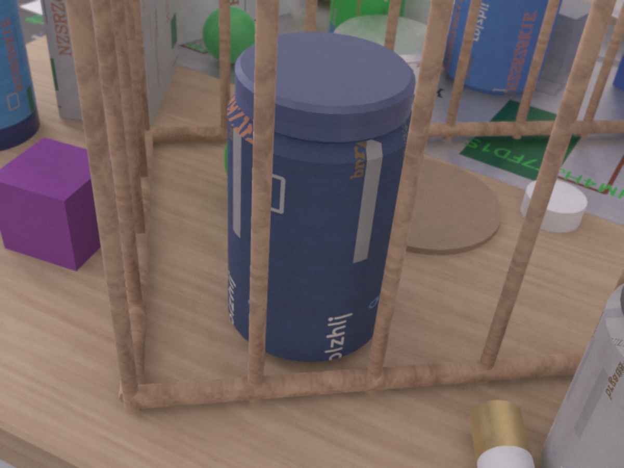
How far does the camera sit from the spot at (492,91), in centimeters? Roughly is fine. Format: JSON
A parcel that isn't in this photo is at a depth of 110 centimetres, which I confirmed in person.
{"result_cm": 54}
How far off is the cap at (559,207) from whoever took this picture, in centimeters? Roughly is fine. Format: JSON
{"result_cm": 41}
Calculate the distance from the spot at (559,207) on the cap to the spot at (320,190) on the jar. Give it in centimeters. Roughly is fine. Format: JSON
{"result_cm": 21}
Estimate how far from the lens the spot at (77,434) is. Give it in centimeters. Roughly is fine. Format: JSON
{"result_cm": 28}
